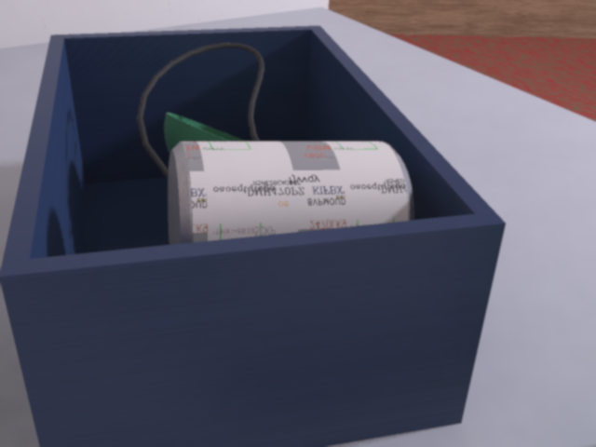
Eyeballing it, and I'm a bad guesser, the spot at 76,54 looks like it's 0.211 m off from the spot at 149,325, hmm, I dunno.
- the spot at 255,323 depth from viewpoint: 0.286 m
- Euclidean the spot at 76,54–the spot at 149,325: 0.293 m
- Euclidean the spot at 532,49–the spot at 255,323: 3.636 m
